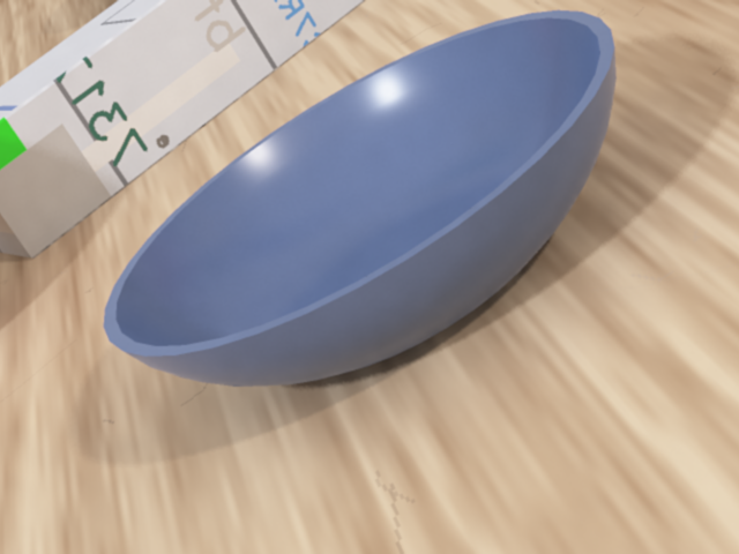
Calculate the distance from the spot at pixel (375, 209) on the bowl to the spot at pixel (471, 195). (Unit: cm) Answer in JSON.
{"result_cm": 2.7}
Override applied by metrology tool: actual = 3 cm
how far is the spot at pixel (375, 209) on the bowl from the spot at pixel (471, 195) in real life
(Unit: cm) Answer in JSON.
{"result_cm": 3}
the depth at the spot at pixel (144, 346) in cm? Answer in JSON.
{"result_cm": 40.7}
